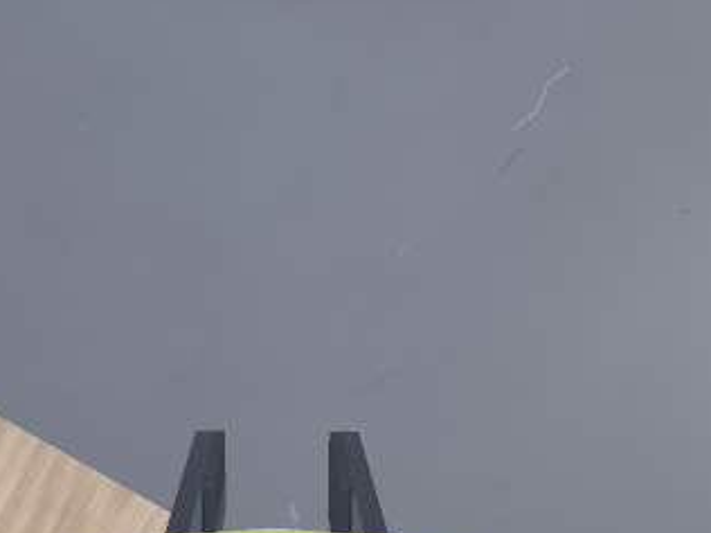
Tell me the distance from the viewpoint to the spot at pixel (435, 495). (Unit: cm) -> 21 cm
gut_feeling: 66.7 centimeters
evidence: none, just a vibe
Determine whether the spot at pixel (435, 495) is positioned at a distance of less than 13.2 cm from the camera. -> no
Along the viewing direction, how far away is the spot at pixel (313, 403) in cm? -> 20.3 cm
